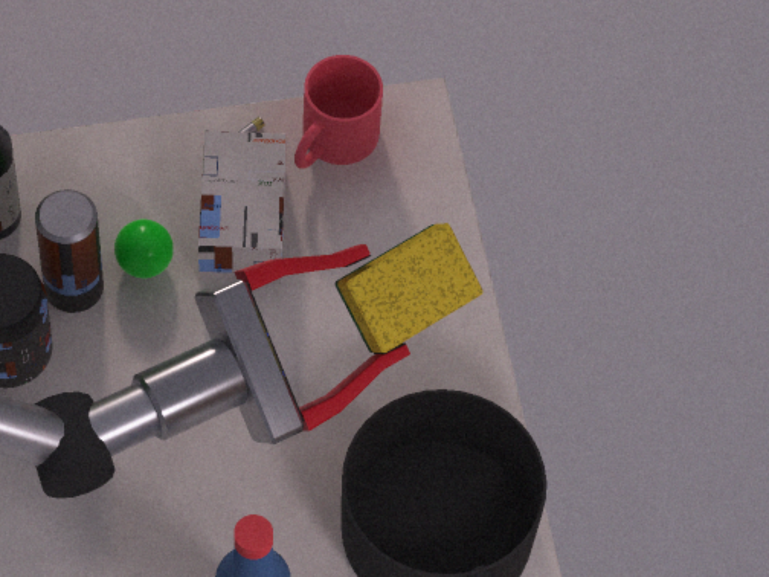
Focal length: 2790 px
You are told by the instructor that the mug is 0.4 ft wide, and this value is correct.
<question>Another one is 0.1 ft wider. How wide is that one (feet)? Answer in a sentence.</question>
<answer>That would be 0.5 ft.</answer>
